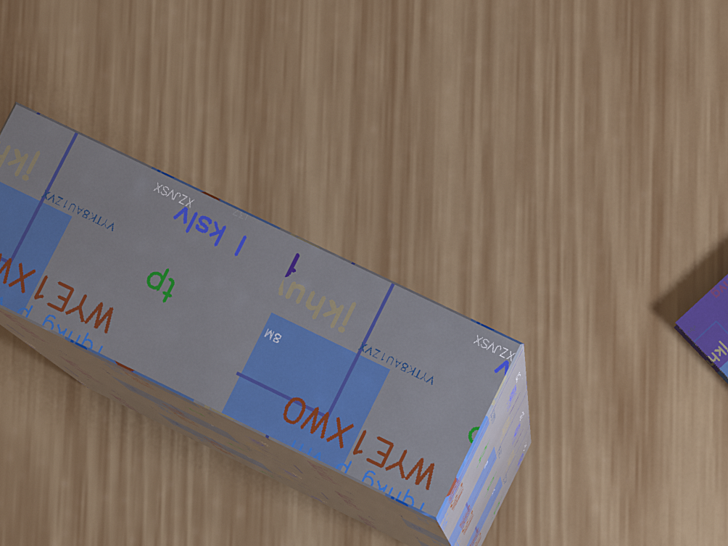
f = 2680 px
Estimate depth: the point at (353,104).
1.161 meters
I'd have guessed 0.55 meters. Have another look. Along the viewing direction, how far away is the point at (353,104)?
1.161 meters
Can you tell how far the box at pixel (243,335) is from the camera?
0.841 meters
